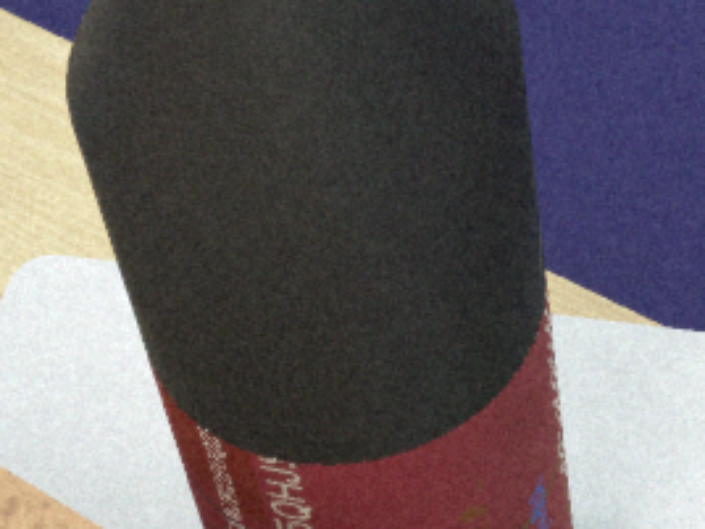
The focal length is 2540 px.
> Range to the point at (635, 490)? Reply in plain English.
Depth: 0.689 m.
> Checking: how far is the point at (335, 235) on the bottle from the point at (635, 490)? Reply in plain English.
Just about 0.251 m.
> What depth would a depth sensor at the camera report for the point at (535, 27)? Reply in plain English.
Somewhere near 1.674 m.
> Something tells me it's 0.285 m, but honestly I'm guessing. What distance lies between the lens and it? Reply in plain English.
Around 1.674 m.
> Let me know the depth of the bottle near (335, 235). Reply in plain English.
I'd say 0.461 m.
